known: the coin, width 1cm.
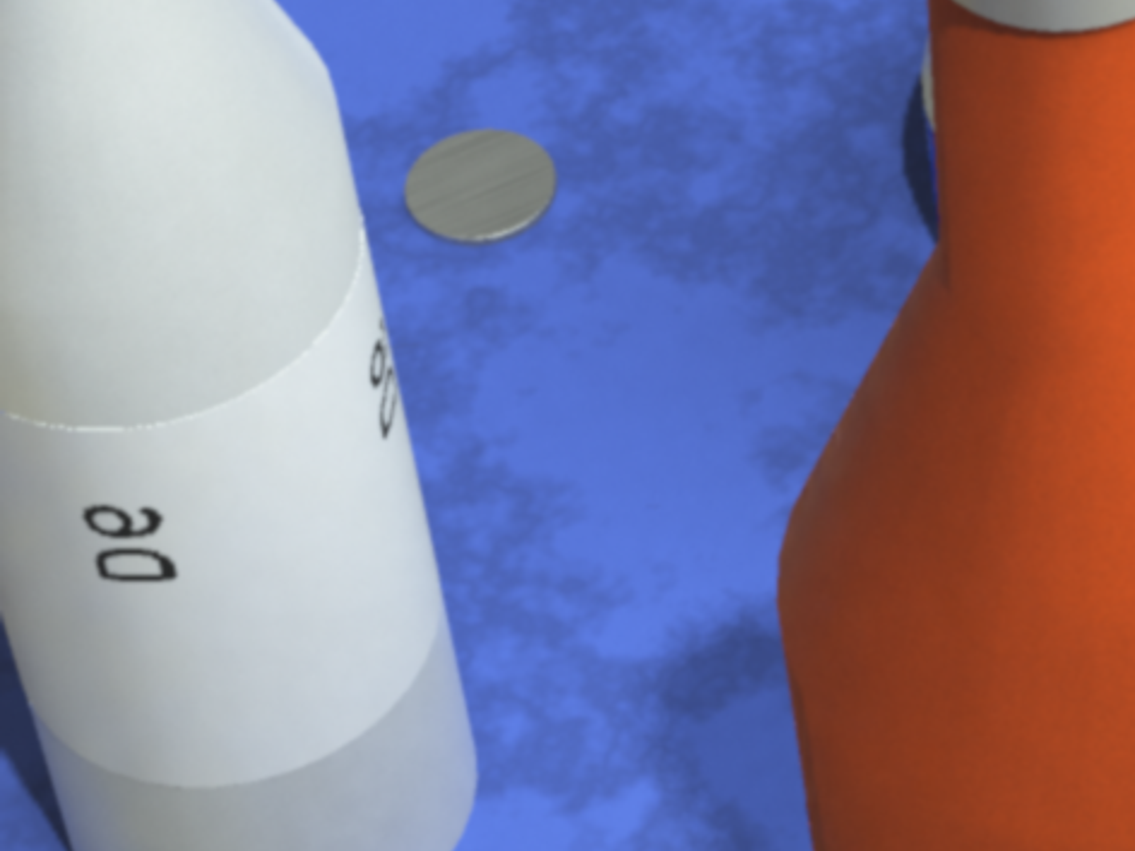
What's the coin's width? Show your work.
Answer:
Physical size = 1.0 cm (given)
Answer: 1.0 cm
